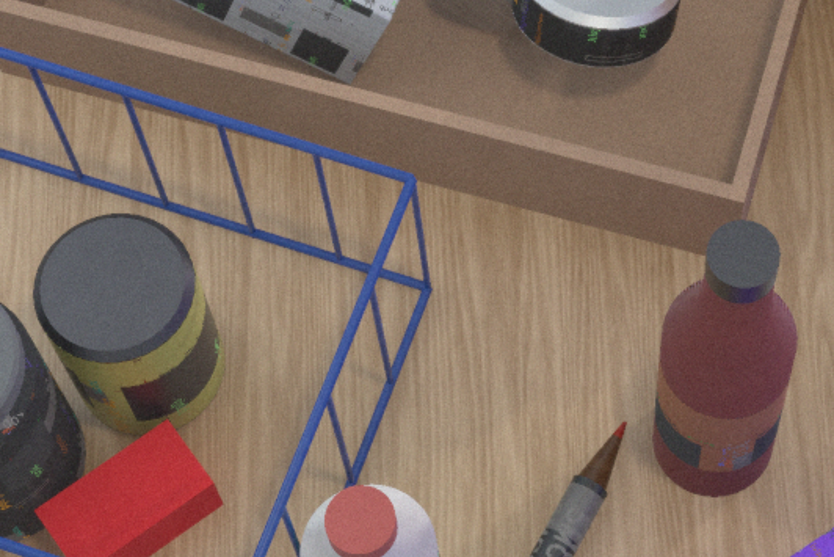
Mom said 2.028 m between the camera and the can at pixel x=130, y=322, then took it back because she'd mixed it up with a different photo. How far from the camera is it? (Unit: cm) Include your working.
Actual size ≈ 7.3 cm
Endpoints: (61, 363), (201, 285)
Apparent size = √((201 − 61)² + (363 − 285)²) = 160 px
Focal length ≈ 2340 px
Depth = focal length × actual size / apparent size = 2340 × 7.3 / 160 = 106.8 cm
